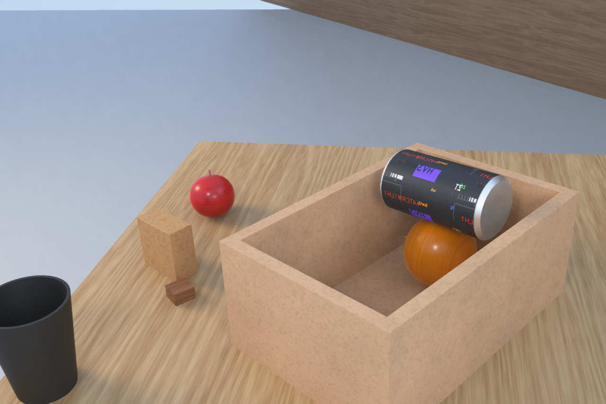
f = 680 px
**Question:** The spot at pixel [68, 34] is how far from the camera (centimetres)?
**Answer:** Its depth is about 469.8 cm.

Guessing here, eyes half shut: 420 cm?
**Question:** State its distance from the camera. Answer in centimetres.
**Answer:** Somewhere near 469.8 cm.

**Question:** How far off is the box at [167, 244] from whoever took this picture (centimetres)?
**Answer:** Roughly 76.6 cm from the viewpoint.

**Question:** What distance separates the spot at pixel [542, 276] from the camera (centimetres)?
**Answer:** Its depth is about 68.3 cm.

